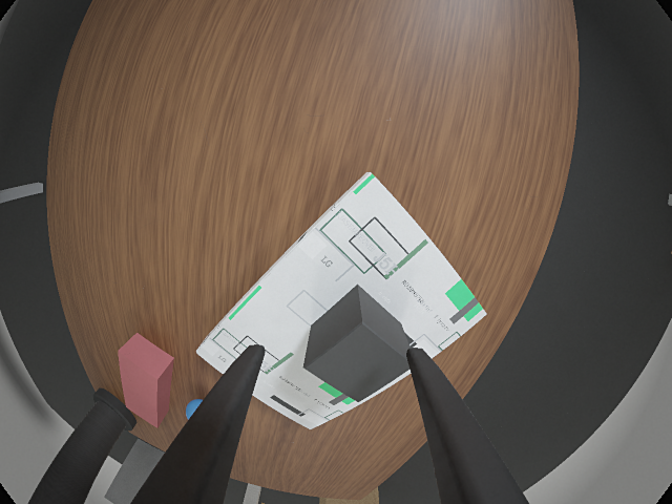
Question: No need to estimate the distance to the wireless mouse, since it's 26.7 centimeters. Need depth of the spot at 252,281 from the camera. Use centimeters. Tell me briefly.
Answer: Estimated at 17.4 centimeters.

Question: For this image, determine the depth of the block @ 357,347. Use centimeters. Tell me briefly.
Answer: That's 11.3 centimeters.

